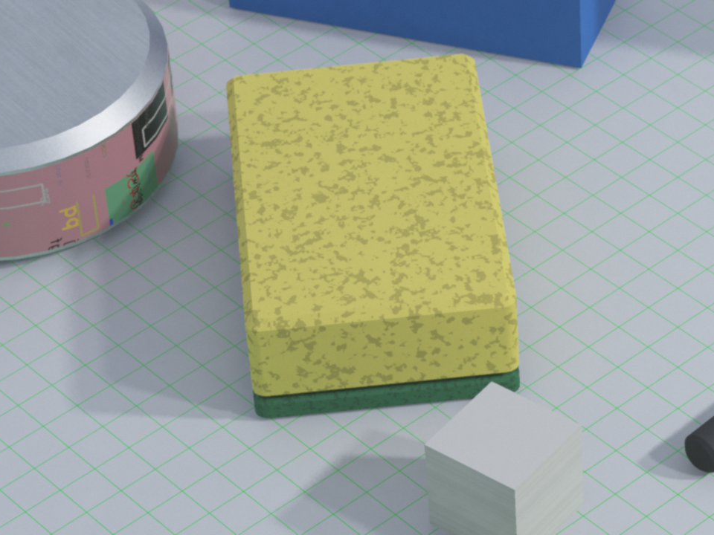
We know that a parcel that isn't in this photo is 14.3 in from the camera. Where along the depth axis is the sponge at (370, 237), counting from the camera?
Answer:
Roughly 29.6 in.
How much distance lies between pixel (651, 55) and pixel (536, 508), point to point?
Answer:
Roughly 7 in.
